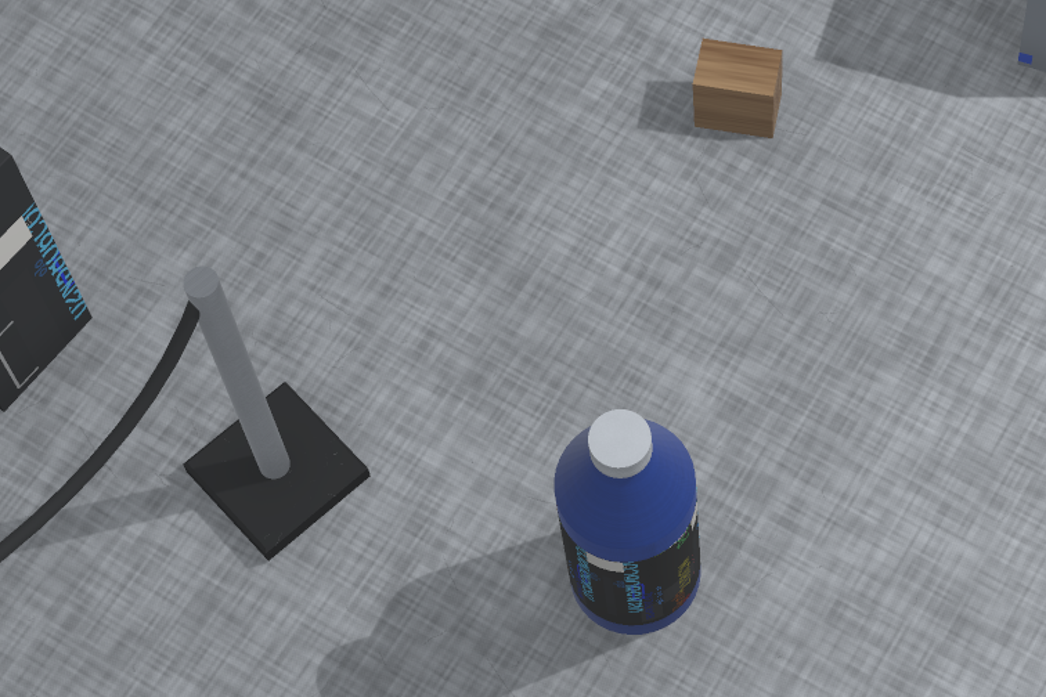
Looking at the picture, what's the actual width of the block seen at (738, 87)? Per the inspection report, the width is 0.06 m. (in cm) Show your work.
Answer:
Actual size ≈ 6.0 cm (from the question)
So the width is 6.0 cm.
